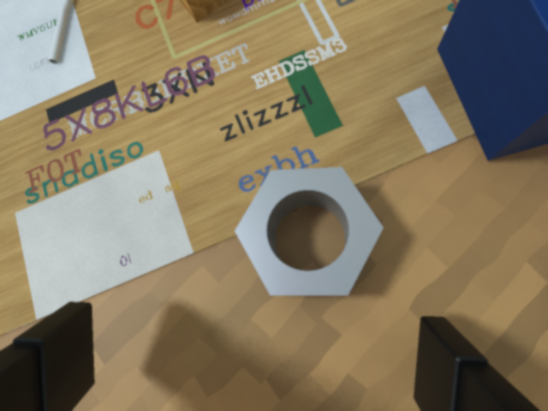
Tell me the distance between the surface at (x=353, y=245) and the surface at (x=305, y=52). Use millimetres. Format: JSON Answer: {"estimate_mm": 84}
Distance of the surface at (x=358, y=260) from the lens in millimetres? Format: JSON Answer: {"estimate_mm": 105}
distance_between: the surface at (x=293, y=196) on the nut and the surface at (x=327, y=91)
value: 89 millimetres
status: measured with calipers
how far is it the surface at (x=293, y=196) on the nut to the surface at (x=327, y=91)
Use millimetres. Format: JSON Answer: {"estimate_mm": 89}
